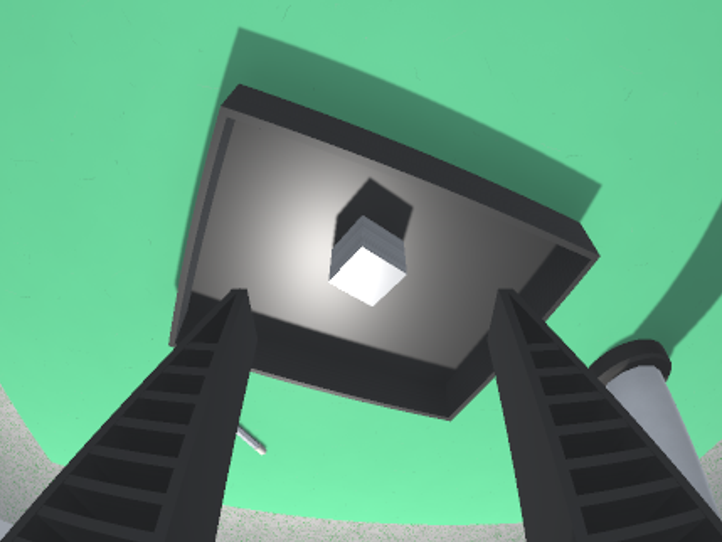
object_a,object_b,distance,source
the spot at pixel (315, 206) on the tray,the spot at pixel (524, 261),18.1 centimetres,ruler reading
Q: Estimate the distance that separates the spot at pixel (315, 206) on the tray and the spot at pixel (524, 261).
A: 18.1 centimetres
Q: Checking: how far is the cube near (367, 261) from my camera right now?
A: 33.2 centimetres
